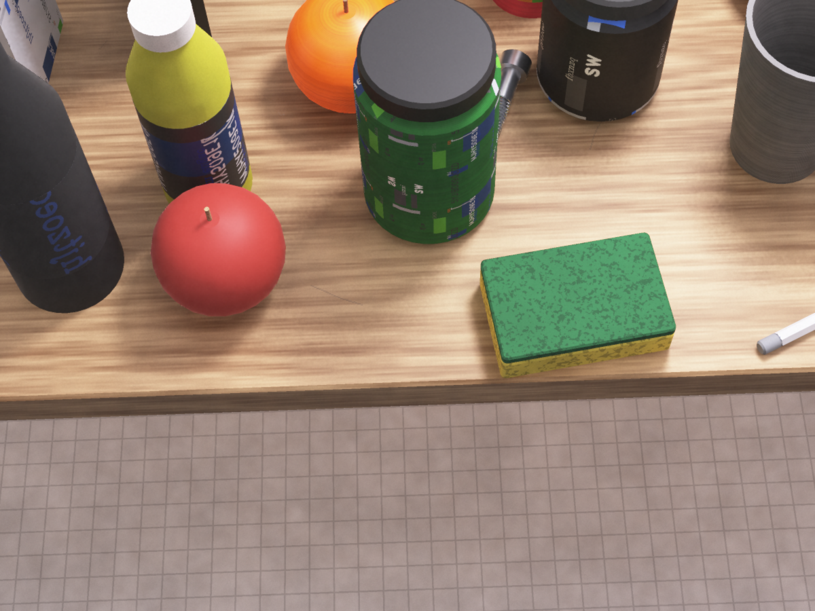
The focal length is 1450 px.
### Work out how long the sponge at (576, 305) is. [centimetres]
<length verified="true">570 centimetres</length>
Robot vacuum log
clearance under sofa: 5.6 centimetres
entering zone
570 centimetres can't be right. It looks like about 9.4 centimetres.

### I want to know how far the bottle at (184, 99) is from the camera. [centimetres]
70.6 centimetres

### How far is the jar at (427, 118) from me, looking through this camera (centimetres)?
68.6 centimetres

